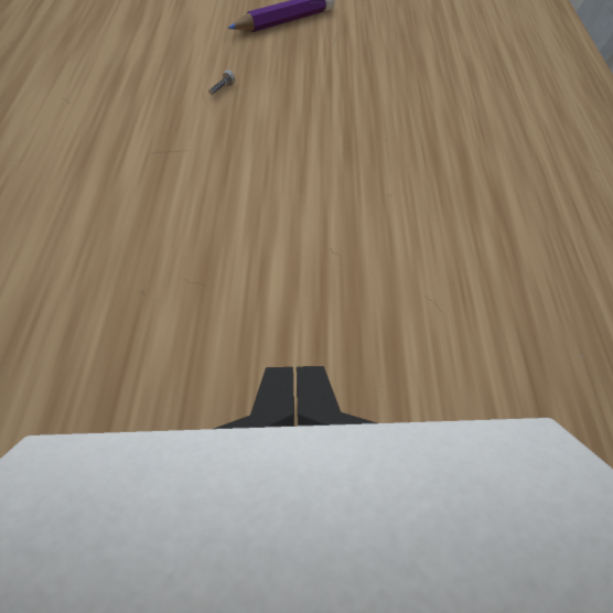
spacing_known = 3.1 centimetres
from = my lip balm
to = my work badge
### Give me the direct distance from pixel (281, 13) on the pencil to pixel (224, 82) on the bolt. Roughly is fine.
approximately 8 centimetres

